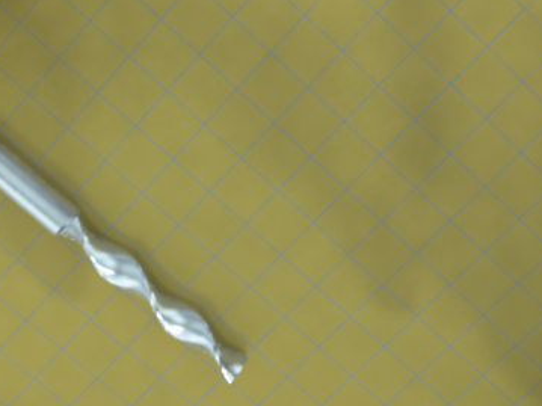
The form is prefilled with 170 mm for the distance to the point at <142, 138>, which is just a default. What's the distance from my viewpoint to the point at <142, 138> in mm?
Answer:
166 mm
